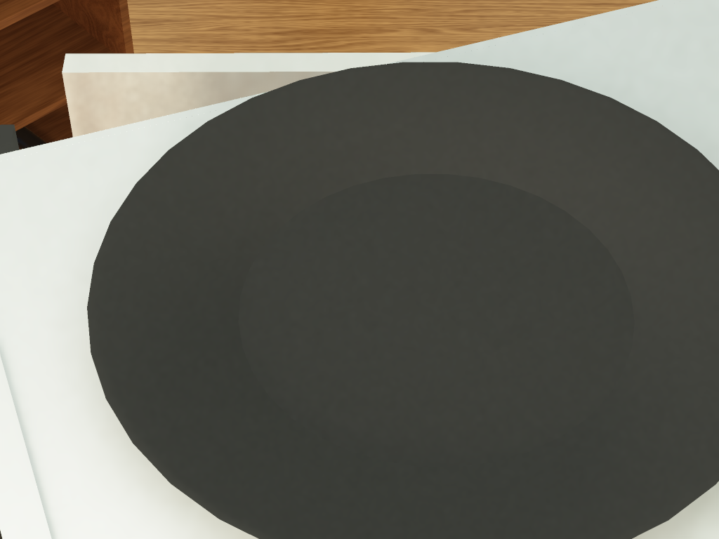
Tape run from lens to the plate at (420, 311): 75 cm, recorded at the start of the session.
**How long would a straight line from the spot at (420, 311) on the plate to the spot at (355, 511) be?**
11 cm

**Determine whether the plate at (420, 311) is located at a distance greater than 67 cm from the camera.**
Yes

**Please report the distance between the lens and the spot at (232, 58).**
146 cm

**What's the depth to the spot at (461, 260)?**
77 cm

